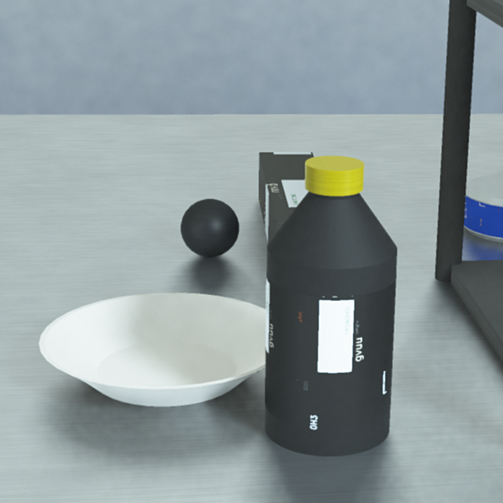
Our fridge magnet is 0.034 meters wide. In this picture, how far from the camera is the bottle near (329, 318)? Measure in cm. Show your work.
True size ≈ 6.6 cm
Endpoints: (266, 304), (394, 307)
Size in pixels = √((394 − 266)² + (307 − 304)²) = 128 px
Focal length ≈ 1330 px
Depth = focal length × true size ÷ size in pixels = 1330 × 6.6 ÷ 128 = 68.6 cm
